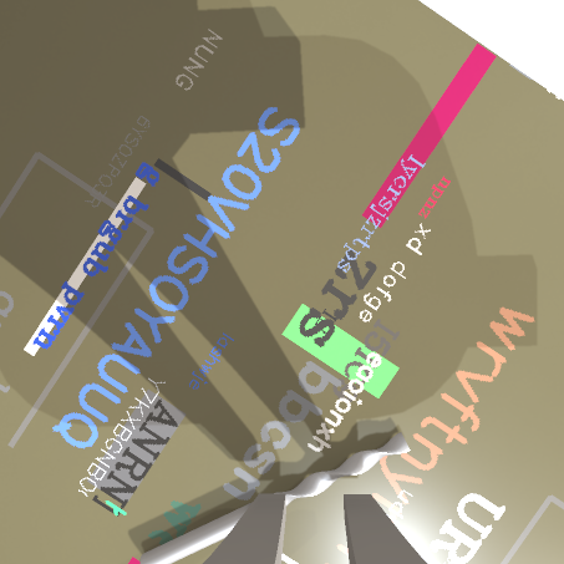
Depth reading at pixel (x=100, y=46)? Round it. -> 10 centimeters
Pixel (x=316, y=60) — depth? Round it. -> 10 centimeters
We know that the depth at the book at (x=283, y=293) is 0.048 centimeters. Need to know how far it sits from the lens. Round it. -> Roughly 10 centimeters. The 0.048 centimeters figure must have the wrong number or unit.
